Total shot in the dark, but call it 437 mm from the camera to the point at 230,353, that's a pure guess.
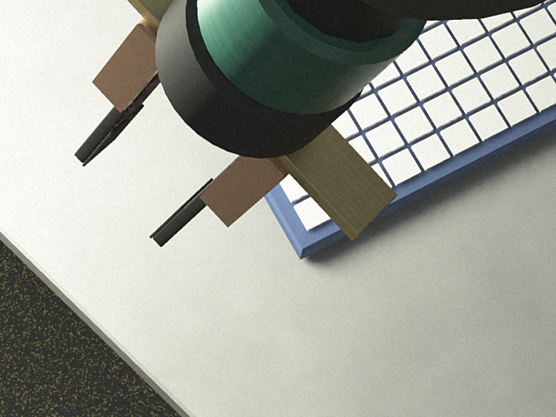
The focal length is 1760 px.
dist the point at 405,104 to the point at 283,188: 86 mm.
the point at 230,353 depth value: 972 mm.
